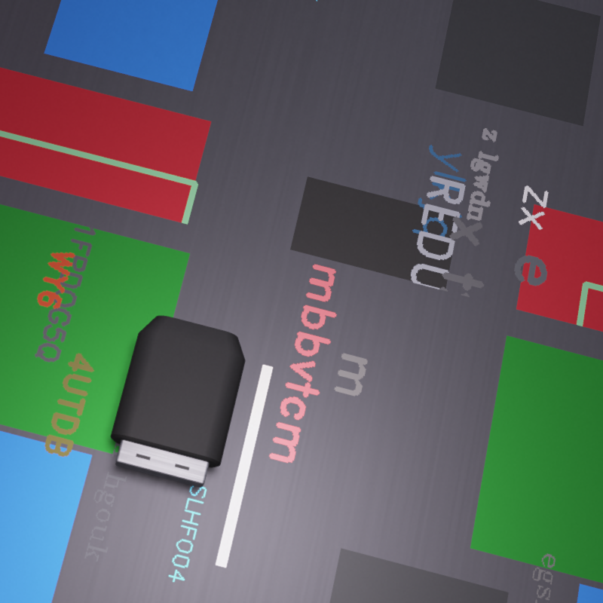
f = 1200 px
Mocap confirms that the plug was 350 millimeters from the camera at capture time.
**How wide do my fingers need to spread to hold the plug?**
~33 millimeters

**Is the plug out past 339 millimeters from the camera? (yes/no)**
Yes

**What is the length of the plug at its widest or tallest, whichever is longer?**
~47 millimeters

